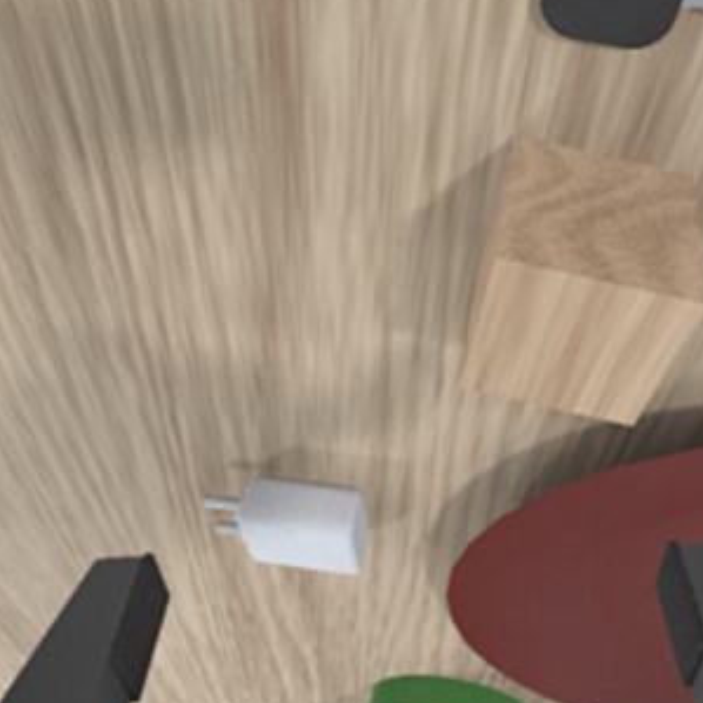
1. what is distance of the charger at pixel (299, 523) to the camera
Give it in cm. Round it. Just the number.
26
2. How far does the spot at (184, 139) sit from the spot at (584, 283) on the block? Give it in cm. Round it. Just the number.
9
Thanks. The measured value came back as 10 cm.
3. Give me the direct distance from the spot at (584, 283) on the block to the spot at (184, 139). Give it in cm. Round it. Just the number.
10
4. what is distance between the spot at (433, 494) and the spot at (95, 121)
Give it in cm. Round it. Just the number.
17
